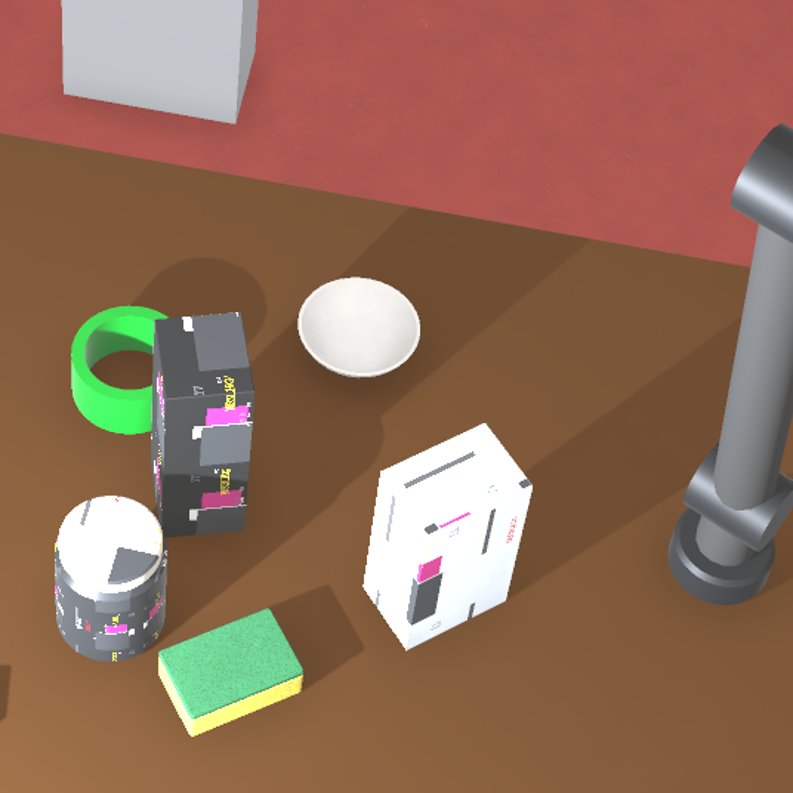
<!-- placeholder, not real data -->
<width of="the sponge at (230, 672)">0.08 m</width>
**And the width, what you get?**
Somewhere near 0.07 m.

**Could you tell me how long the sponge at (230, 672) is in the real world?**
Roughly 0.1 m.

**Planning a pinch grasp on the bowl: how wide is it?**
Close to 0.1 m.

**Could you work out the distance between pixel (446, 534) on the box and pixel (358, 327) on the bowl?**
0.34 m

